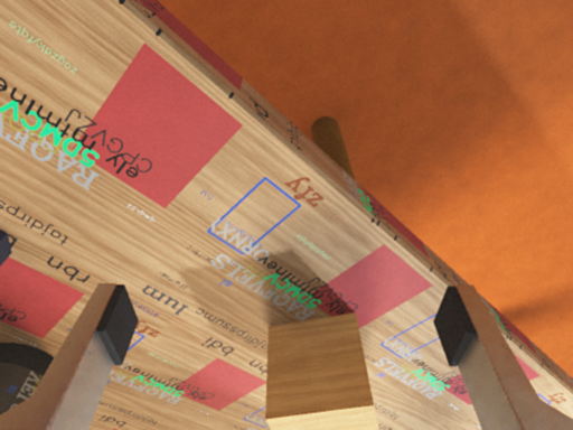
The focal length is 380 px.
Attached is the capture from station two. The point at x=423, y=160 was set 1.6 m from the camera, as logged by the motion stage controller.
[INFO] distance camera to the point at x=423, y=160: 1.6 m
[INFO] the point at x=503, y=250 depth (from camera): 1.92 m
